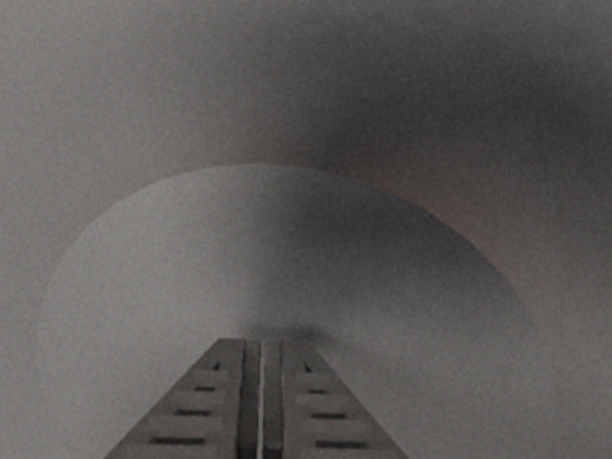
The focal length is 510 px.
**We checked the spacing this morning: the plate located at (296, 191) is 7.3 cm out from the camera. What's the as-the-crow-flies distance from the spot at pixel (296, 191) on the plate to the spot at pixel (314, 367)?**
I get 2.5 cm.

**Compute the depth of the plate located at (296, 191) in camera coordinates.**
The depth is 7.3 cm.

